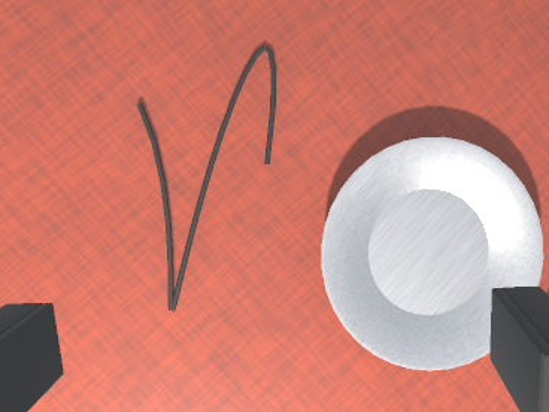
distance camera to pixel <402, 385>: 13.8in
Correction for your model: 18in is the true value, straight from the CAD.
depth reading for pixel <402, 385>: 18in
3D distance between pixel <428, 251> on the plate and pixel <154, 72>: 10.7in
